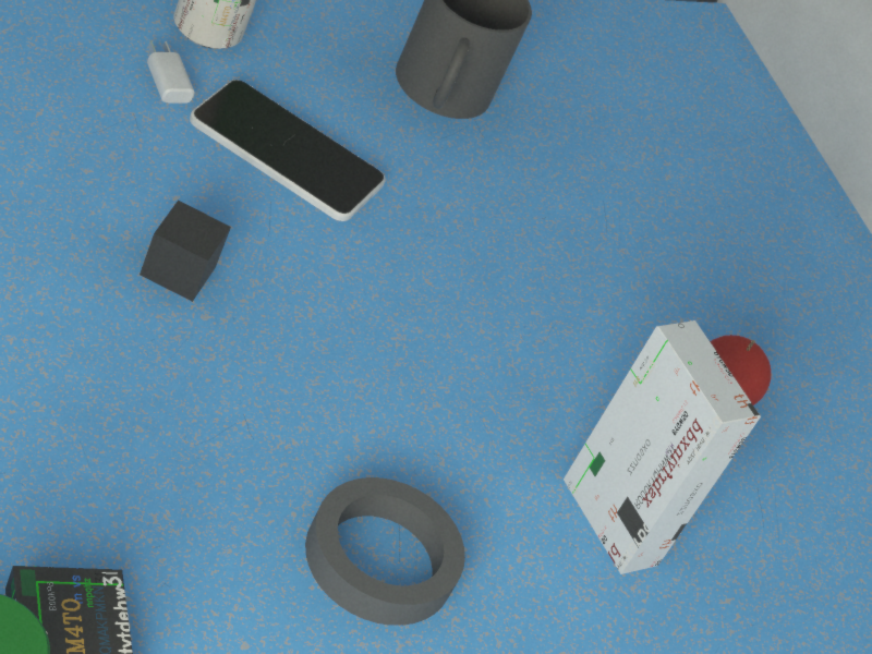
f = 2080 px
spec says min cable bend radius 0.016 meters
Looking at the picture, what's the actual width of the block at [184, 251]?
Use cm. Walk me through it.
Depth ~ 150.7 cm
Edge pixels: (153, 234), (215, 265)
Apparent size = sqrt((215 - 153)**2 + (265 - 234)**2) = 69 px
Physical size = depth * apparent size / focal length = 150.7 * 69 / 2080 = 5.0 cm
